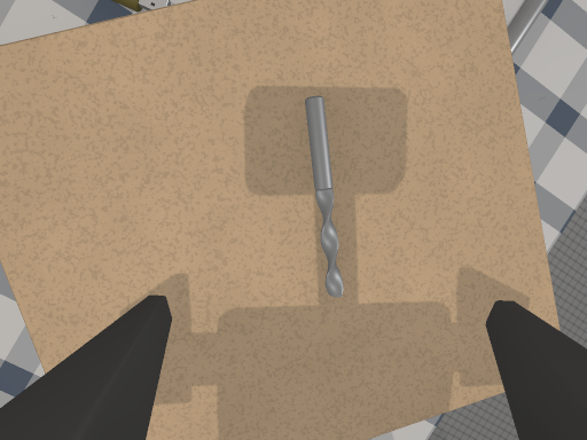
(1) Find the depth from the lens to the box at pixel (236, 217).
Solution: 149 mm
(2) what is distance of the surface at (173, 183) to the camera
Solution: 145 mm
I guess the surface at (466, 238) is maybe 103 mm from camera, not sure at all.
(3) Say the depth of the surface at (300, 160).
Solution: 150 mm
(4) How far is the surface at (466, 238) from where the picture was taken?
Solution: 162 mm
